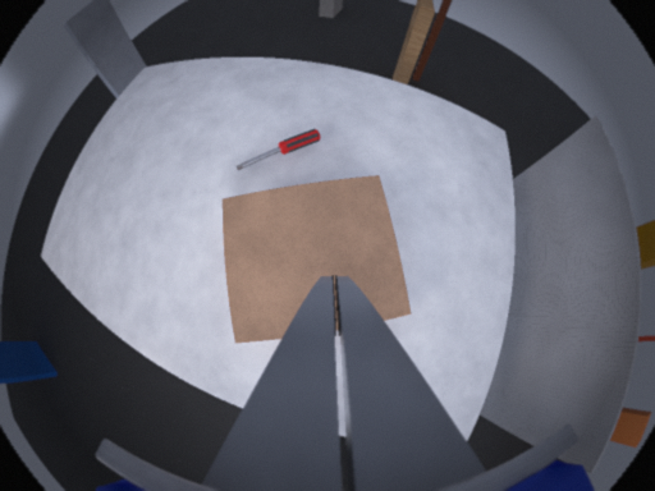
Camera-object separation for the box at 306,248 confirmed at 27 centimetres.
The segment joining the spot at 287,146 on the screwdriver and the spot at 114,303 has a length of 41 centimetres.
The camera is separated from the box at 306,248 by 27 centimetres.
